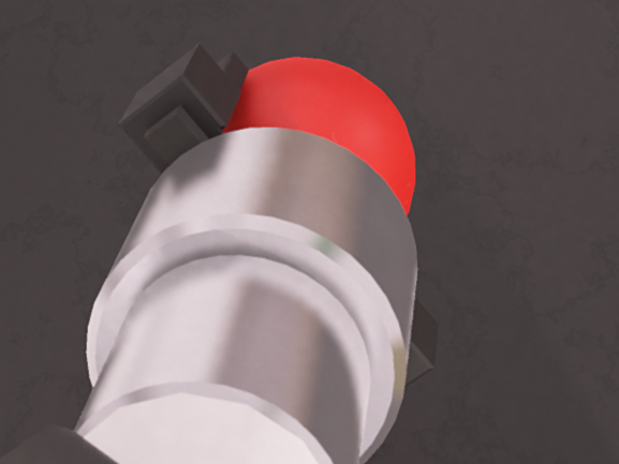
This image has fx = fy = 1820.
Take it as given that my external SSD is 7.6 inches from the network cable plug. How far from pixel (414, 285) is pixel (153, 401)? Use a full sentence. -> As the crow flies, pixel (153, 401) to pixel (414, 285) is 4.9 inches.
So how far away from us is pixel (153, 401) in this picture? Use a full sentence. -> Along the camera's viewing axis, pixel (153, 401) is 13.6 inches out.
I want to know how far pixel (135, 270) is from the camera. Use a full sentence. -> Relative to the camera, pixel (135, 270) sits at a depth of 16.2 inches.
